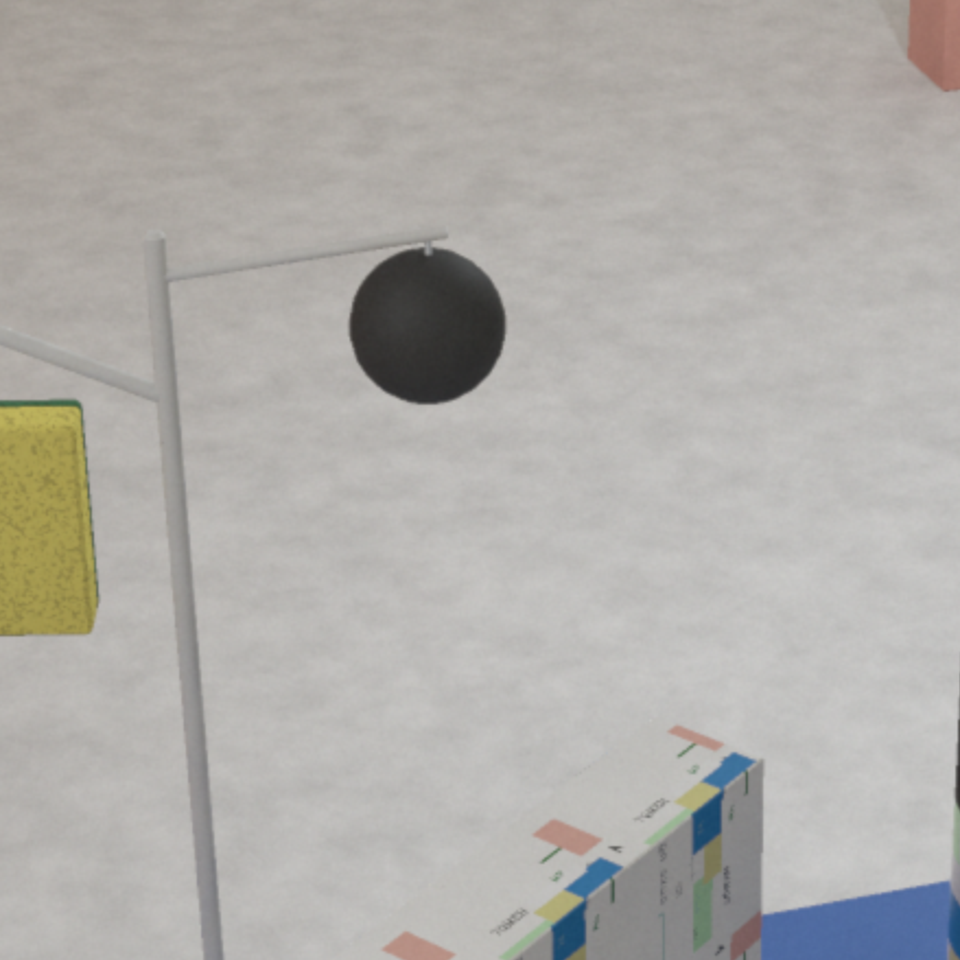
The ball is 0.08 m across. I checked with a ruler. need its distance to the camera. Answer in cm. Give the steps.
Real size = 8.0 cm (as stated)
Edges: (350, 325), (504, 325)
Size in the image = 504 − 350 = 154 px
Focal length ≈ 3130 px
Depth = focal length × real size / size in the image = 3130 × 8.0 / 154 = 162.6 cm
